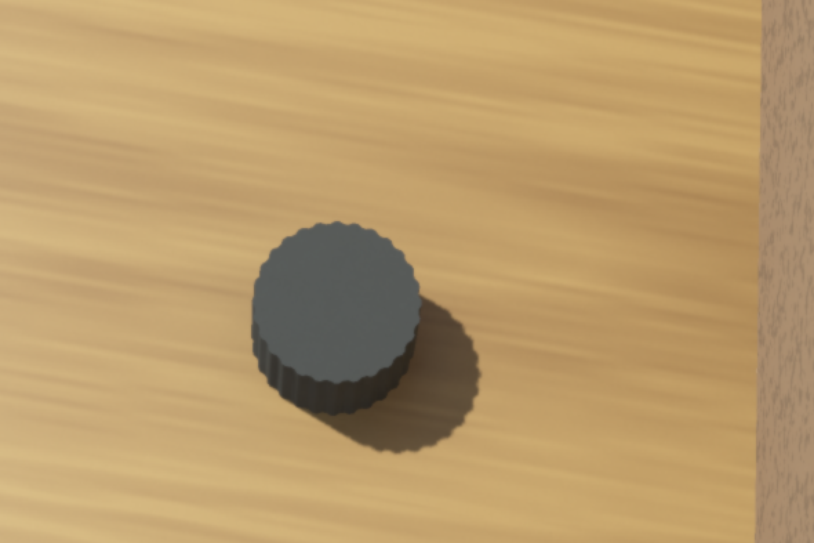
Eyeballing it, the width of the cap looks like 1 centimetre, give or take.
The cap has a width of 1.7 centimetres.
